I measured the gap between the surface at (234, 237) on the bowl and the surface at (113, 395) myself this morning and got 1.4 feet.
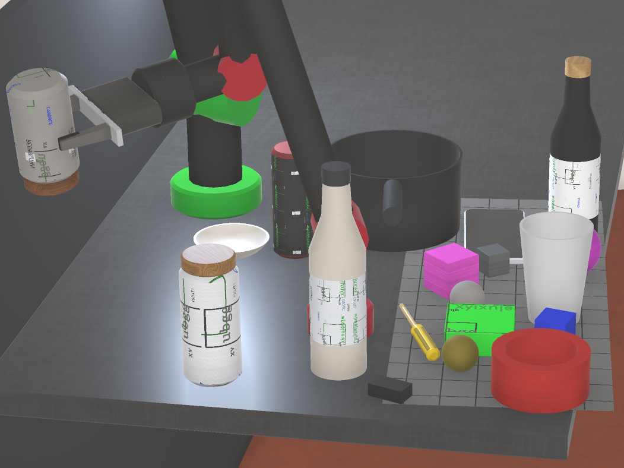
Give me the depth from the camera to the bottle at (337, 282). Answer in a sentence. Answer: The depth of the bottle at (337, 282) is 7.5 feet.
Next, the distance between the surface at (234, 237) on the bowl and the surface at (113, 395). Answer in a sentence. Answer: A straight line from the surface at (234, 237) on the bowl to the surface at (113, 395) would be 1.4 feet long.
